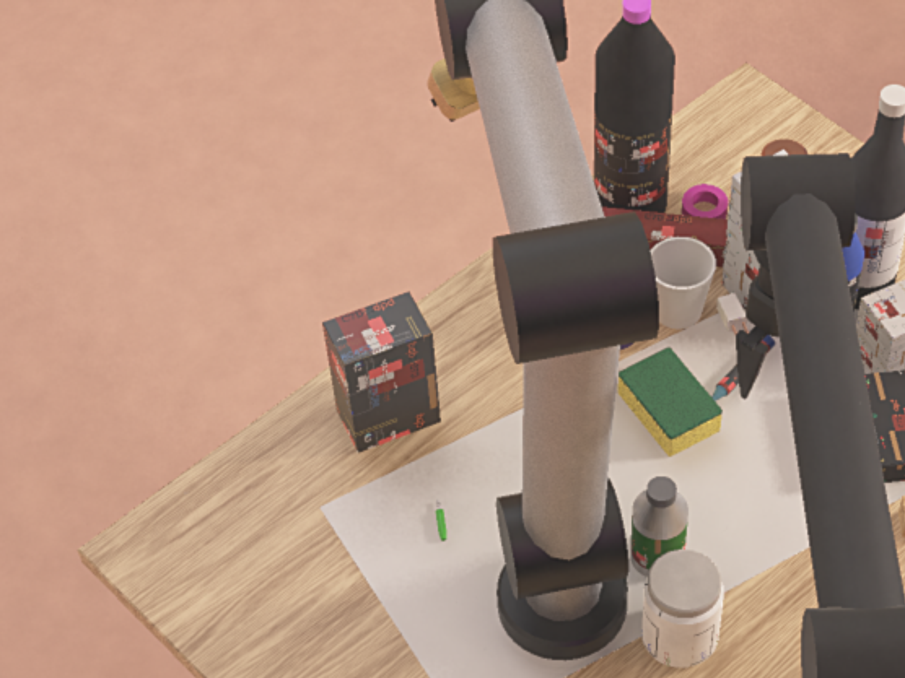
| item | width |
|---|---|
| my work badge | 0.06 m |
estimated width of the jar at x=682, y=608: 0.07 m
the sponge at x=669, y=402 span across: 0.08 m
